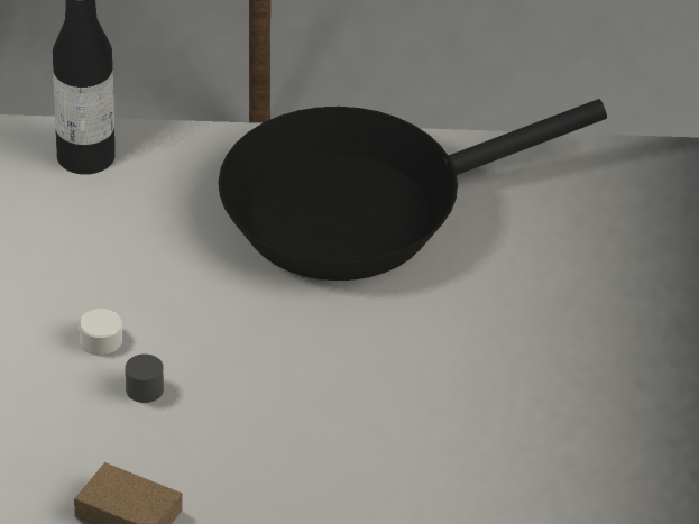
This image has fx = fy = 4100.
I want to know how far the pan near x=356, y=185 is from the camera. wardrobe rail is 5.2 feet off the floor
13.7 feet
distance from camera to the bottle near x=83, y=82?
13.4 feet
